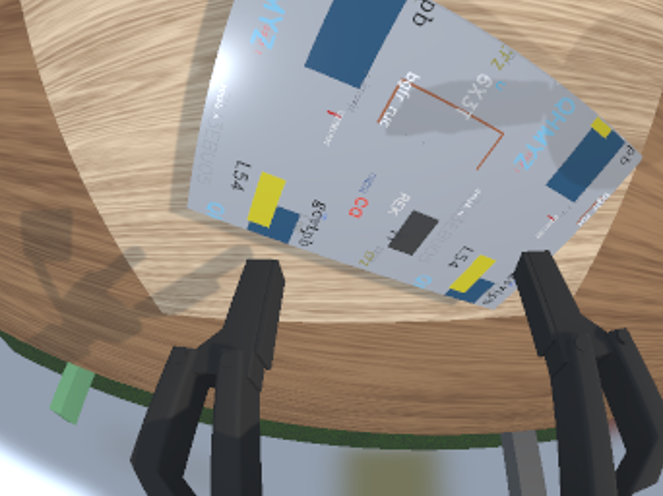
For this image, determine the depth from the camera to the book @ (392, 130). about 6.1 in
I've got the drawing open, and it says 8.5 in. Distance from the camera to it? 8.5 in
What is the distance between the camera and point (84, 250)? about 15 in
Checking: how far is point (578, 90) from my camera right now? about 7.7 in
